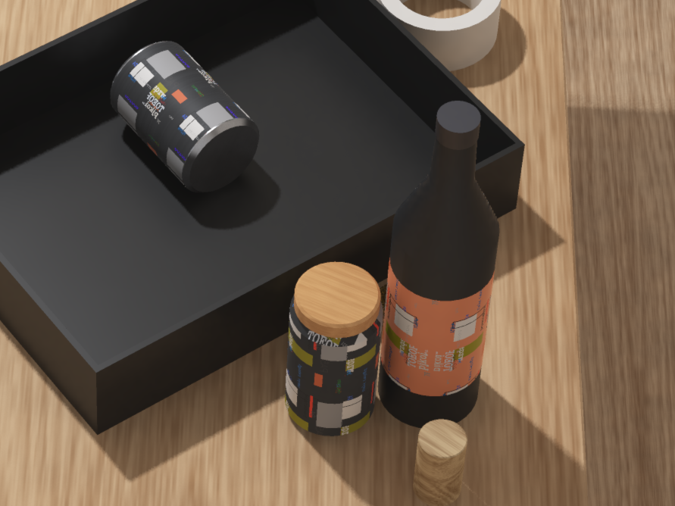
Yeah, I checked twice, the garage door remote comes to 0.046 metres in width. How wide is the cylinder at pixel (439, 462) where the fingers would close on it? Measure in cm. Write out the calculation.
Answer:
Depth ≈ 225.2 cm
Endpoints: (416, 460), (463, 465)
Size in the image = √((463 − 416)² + (465 − 460)²) = 47 px
Focal length ≈ 3110 px
Actual size = depth × size in the image / focal length = 225.2 × 47 / 3110 = 3.4 cm
